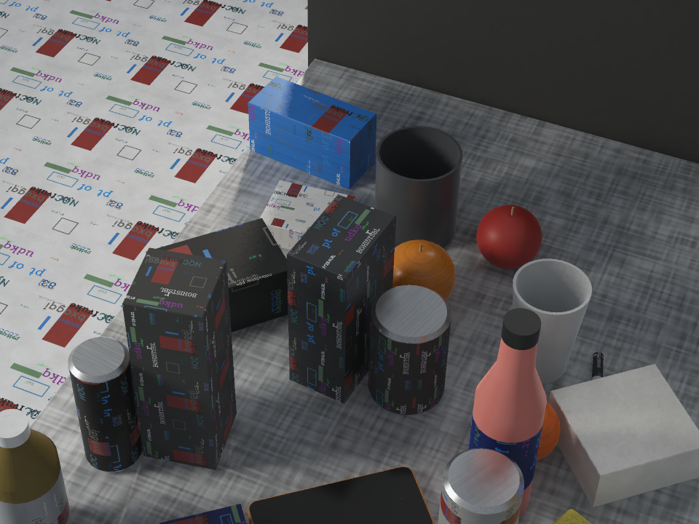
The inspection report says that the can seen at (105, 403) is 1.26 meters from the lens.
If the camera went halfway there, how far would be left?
It works out to 0.63 meters.

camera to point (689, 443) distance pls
That's 1.31 meters.

